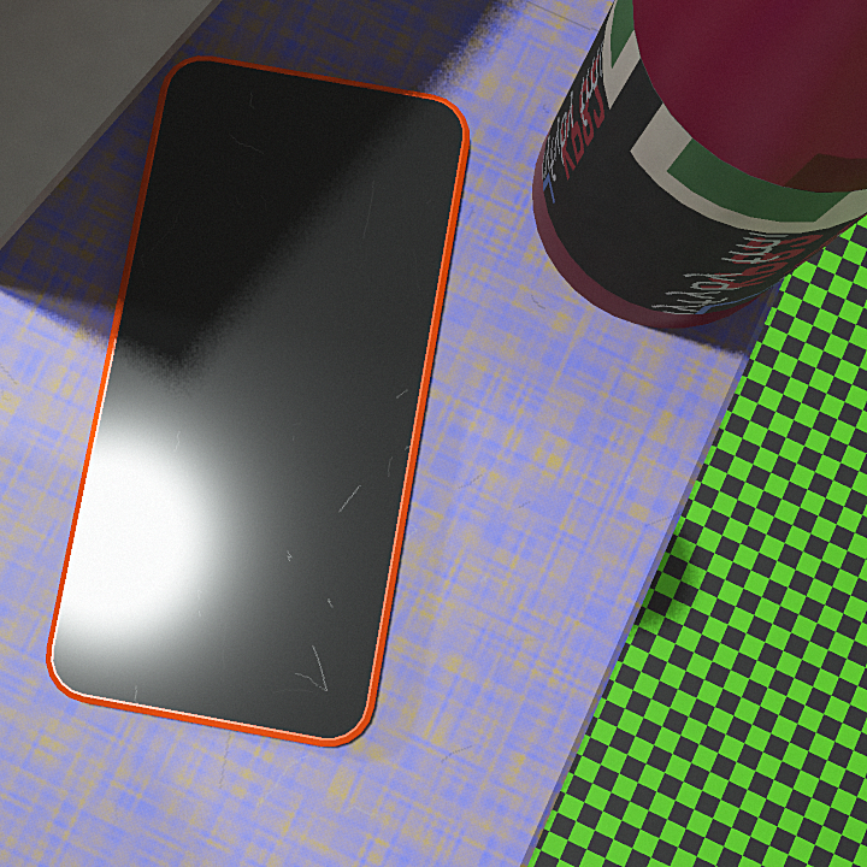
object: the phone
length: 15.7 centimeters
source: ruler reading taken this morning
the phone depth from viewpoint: 34.7 centimeters
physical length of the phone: 15.7 centimeters
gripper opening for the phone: 7.6 centimeters
